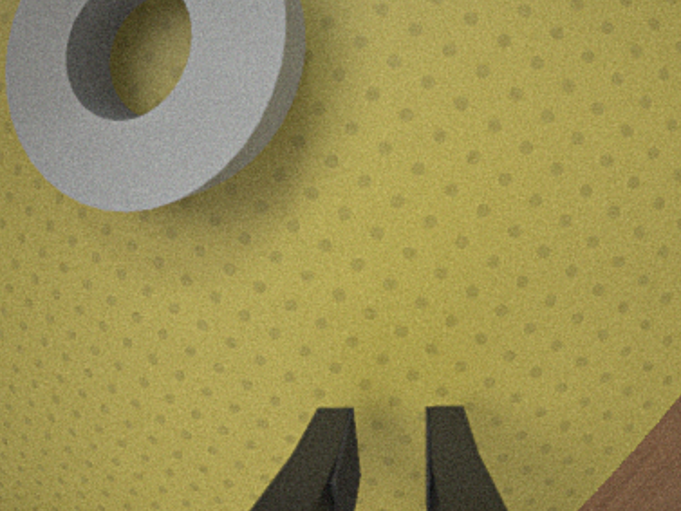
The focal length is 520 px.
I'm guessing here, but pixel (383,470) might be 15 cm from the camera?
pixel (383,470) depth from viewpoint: 13.8 cm
